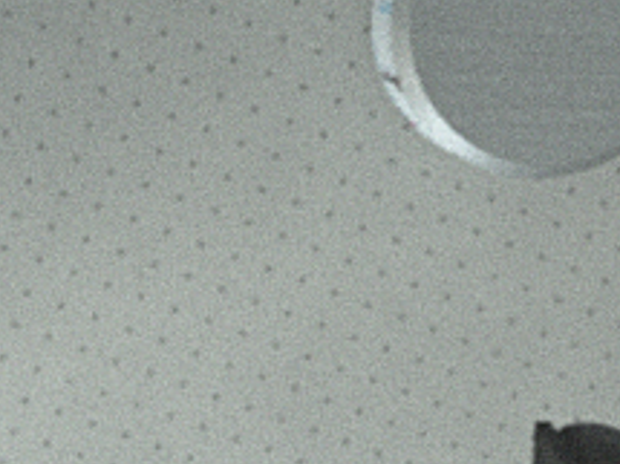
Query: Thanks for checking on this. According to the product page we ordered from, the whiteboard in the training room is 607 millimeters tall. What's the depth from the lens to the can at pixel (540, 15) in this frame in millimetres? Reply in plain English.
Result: The depth is 279 millimeters.
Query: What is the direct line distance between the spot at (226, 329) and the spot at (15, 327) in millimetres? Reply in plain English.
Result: About 65 millimeters, straight-line.
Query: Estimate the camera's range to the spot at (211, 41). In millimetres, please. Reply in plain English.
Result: 302 millimeters, roughly.
